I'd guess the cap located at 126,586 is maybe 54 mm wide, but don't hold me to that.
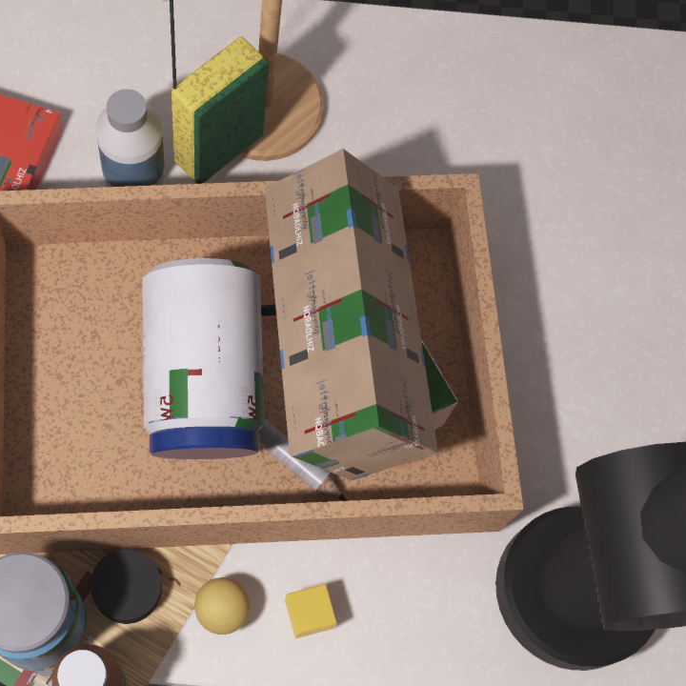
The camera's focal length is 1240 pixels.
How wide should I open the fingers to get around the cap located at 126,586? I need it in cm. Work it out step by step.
Distance ≈ 88.8 cm
Edge pixels: (90, 586), (161, 586)
Apparent span = 161 − 90 = 71 px
True span = distance × apparent span ÷ focal length = 88.8 × 71 ÷ 1240 = 5.1 cm
